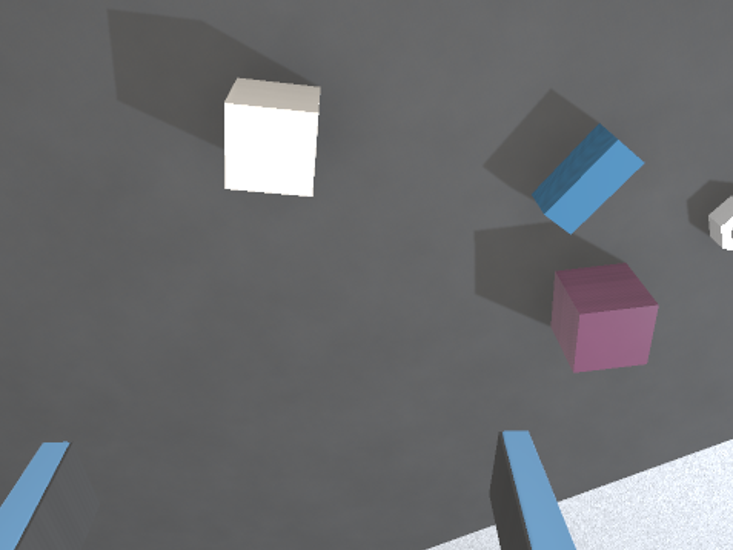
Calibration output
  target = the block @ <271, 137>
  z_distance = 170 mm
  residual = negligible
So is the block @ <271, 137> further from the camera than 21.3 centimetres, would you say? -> No
